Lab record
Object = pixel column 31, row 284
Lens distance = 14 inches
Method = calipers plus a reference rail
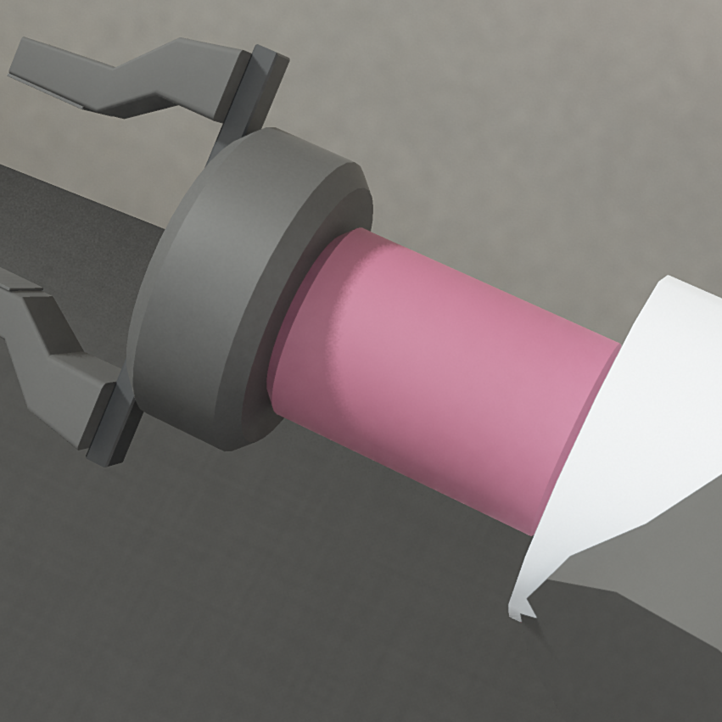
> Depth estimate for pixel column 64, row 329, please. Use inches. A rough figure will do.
Depth: 14 inches.
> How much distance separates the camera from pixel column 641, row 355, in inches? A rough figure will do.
The camera is 12 inches from pixel column 641, row 355.
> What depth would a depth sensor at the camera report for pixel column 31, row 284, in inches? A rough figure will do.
It's 14 inches, as stated.
